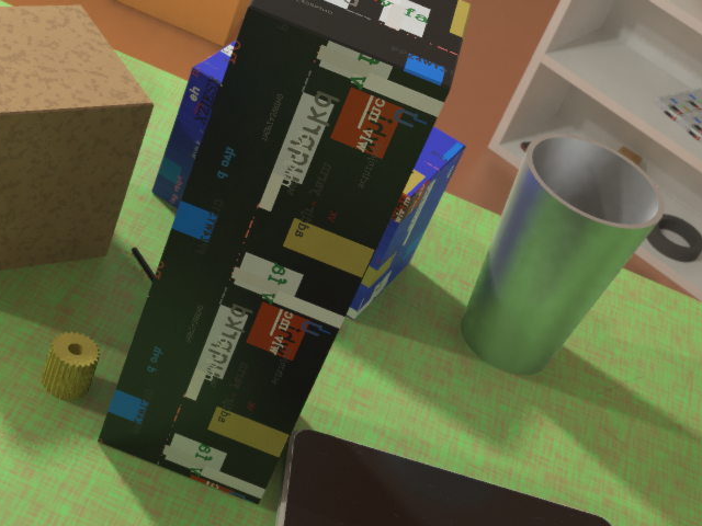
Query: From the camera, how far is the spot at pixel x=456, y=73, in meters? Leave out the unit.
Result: 2.892
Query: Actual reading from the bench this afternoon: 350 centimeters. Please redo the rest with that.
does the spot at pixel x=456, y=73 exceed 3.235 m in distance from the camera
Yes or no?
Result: Yes.
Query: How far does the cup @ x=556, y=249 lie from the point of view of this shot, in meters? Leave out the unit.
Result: 0.824
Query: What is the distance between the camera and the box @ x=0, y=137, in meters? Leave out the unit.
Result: 0.736
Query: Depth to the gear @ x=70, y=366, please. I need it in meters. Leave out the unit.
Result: 0.732
